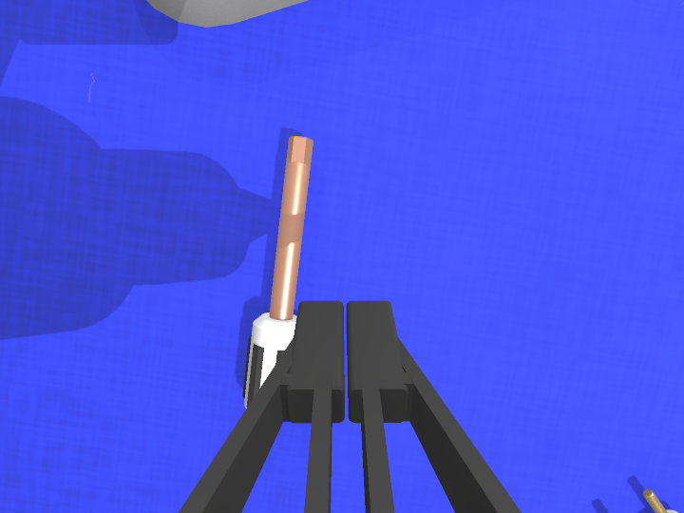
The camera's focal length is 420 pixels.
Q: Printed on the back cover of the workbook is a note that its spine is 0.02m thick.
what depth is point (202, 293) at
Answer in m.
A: 0.18m
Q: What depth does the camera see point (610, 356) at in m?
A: 0.19m
